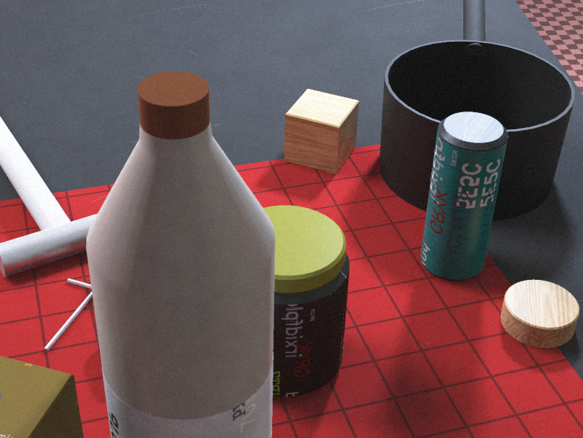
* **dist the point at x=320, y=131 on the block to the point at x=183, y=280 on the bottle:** 49.1 cm
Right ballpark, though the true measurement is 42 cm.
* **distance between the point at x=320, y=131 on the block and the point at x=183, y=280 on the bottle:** 42 cm
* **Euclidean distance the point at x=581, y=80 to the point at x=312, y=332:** 196 cm
